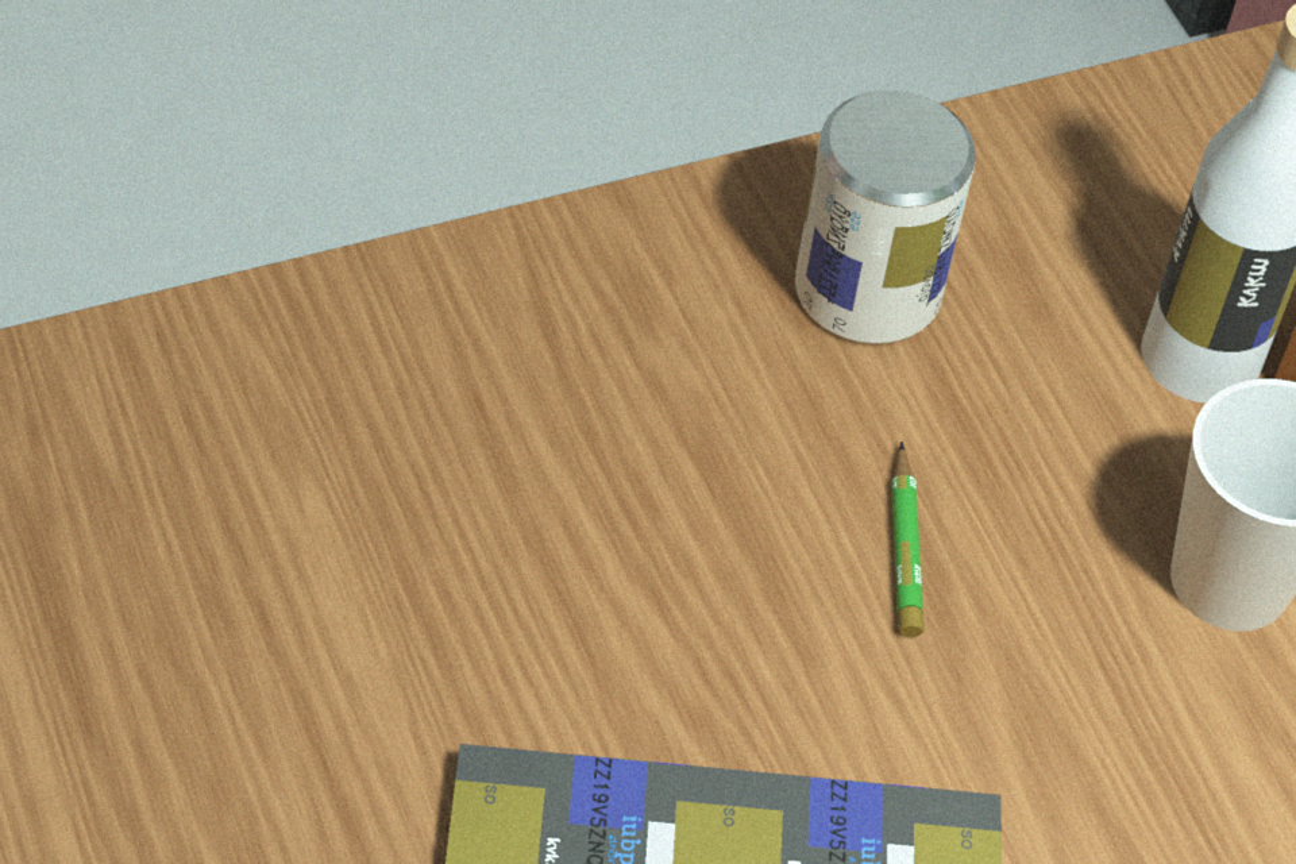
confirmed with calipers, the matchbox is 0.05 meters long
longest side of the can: 0.13 meters
